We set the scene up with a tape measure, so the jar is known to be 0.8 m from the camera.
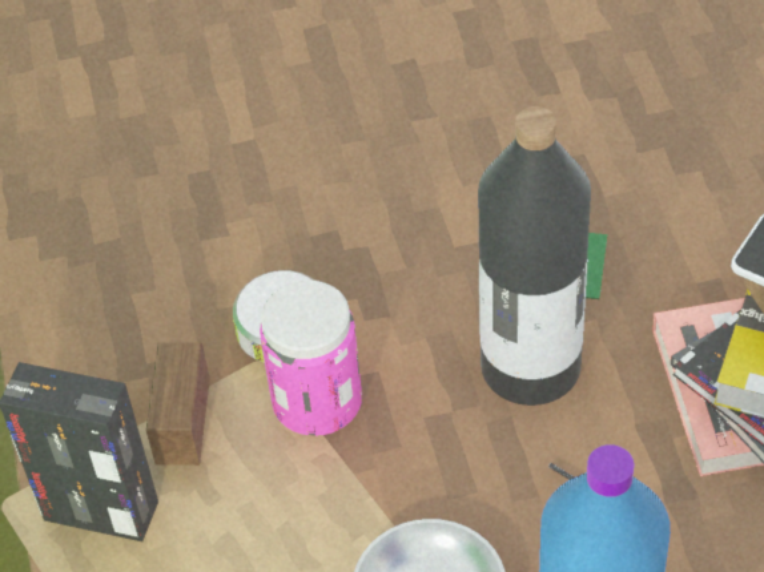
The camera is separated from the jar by 0.8 m.
